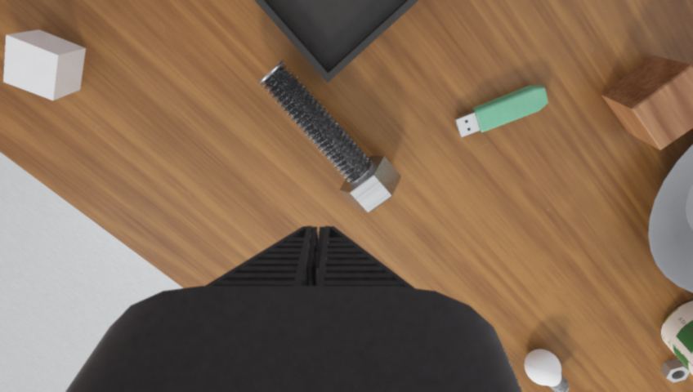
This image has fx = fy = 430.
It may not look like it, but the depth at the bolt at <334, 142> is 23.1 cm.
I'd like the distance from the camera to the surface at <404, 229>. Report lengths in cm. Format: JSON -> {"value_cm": 28}
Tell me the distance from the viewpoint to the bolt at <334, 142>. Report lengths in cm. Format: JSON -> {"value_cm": 23.1}
